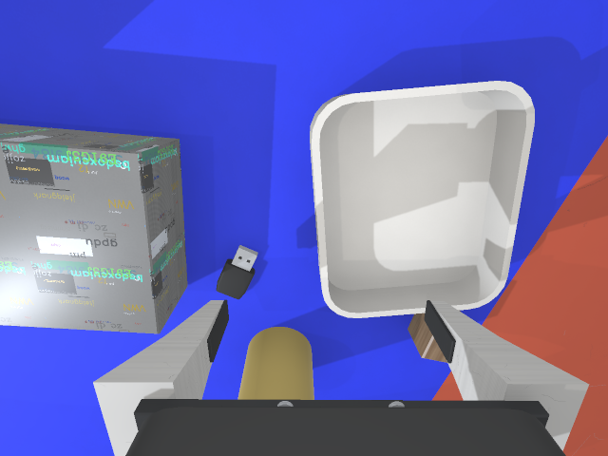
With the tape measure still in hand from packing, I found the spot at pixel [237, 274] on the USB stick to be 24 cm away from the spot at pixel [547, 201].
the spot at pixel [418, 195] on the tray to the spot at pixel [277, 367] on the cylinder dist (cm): 16.3
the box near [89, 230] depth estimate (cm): 18
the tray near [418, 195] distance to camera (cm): 23.4
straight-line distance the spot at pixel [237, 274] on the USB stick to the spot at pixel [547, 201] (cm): 24
